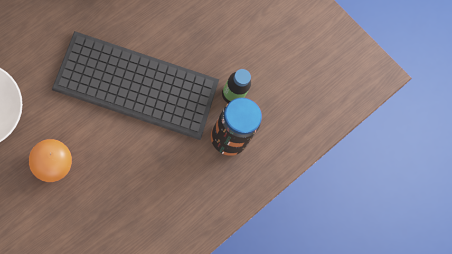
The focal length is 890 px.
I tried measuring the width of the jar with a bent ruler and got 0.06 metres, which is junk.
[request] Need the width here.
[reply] 0.07 metres
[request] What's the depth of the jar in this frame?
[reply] 1.58 metres
